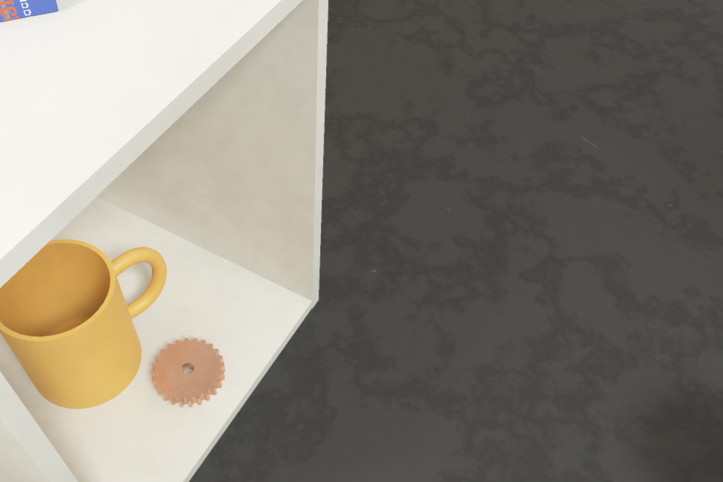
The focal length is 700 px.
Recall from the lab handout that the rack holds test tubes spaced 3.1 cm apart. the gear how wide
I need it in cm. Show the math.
Depth ≈ 47.3 cm
Opposite edges: (152, 380), (224, 364)
Size in pixels = √((224 − 152)² + (380 − 364)²) = 74 px
True size = depth × size in pixels / focal length = 47.3 × 74 / 700 = 5.0 cm
